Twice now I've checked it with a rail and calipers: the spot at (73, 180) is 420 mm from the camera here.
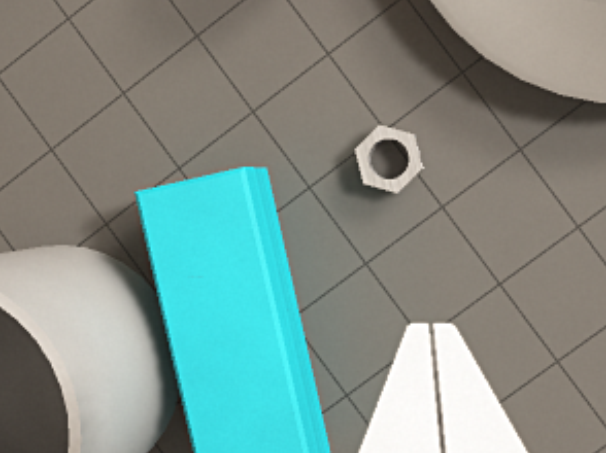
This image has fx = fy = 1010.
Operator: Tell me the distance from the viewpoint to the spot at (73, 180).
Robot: 420 mm
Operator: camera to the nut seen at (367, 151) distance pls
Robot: 388 mm
